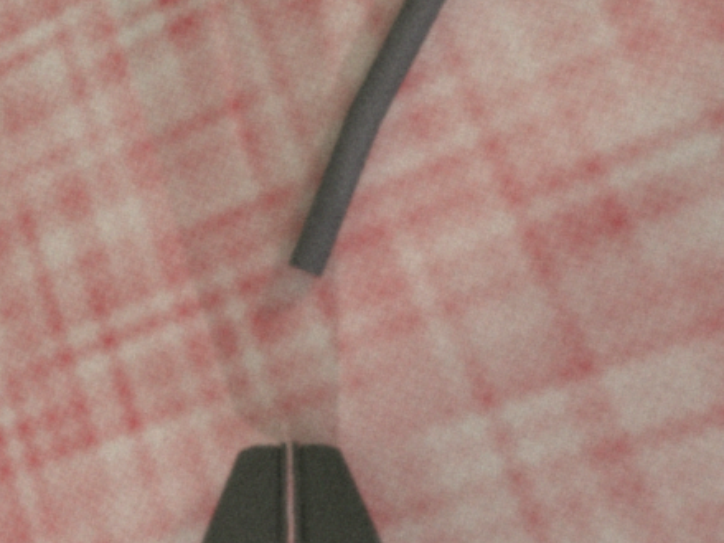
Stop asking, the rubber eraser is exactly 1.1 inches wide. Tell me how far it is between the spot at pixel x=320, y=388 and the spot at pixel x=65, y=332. 1.8 inches.
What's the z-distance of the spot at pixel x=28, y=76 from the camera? 4.5 inches.
